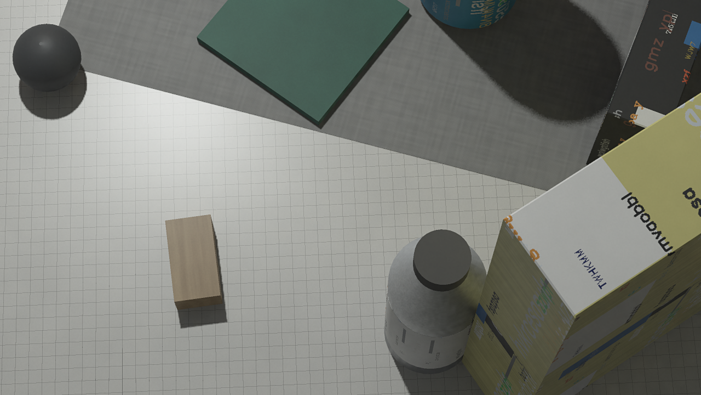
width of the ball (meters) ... 0.042
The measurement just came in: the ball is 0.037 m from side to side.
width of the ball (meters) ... 0.037
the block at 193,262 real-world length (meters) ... 0.049
